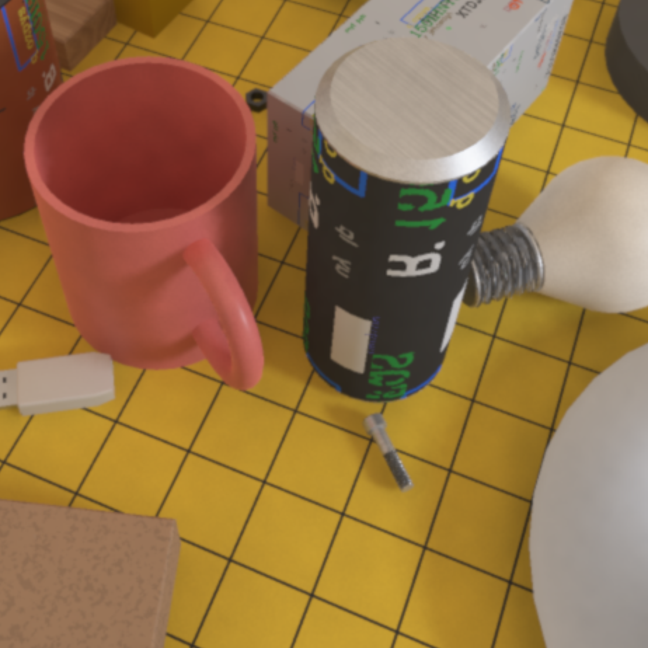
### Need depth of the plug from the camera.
14.2 in.

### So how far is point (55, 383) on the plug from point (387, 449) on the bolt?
4.7 in.

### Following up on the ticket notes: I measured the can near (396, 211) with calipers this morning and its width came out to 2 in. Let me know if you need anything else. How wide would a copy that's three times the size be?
6 in.

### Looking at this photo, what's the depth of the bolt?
13.9 in.

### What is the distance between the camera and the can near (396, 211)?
10.8 in.

